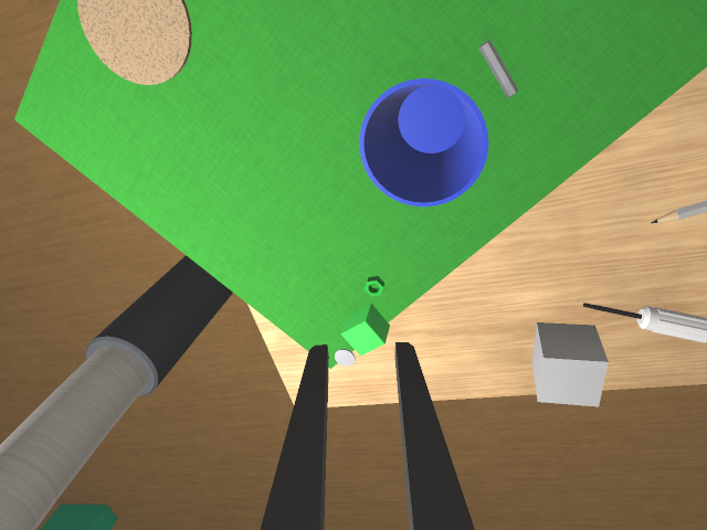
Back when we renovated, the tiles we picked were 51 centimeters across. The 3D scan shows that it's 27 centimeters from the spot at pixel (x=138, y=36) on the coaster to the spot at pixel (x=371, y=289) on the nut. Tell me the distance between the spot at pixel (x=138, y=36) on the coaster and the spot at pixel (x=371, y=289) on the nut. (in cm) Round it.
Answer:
27
